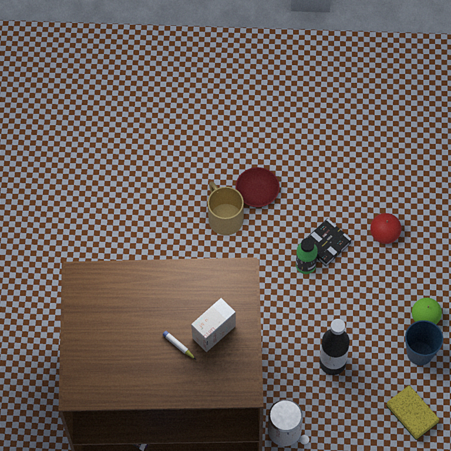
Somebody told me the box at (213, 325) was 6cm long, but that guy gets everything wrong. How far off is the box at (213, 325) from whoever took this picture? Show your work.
True span ≈ 9.7 cm
Endpoints: (195, 341), (231, 308)
Span in pixels = √((231 − 195)² + (341 − 308)²) = 49 px
Focal length ≈ 1660 px
Distance = focal length × true span ÷ span in pixels = 1660 × 9.7 ÷ 49 = 328.6 cm
